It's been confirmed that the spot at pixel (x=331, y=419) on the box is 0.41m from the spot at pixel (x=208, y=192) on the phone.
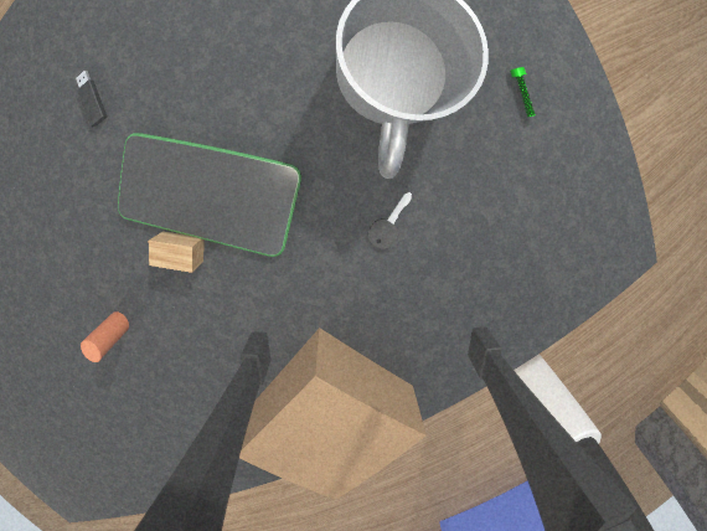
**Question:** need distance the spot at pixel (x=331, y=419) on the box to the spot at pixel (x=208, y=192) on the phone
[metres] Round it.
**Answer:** 0.41m.

